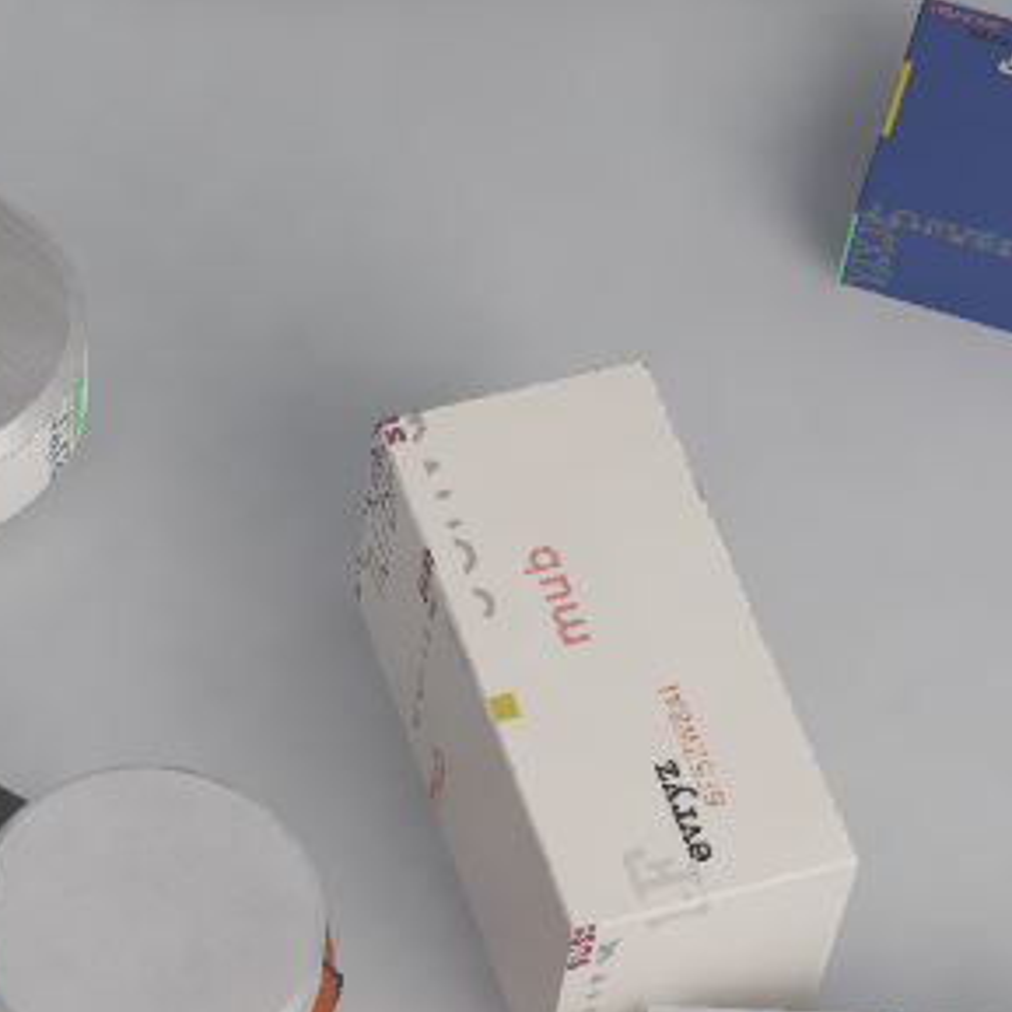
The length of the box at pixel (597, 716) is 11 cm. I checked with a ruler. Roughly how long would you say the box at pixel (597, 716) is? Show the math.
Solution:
True size = 11.0 cm (as stated)
Answer: 11.0 cm
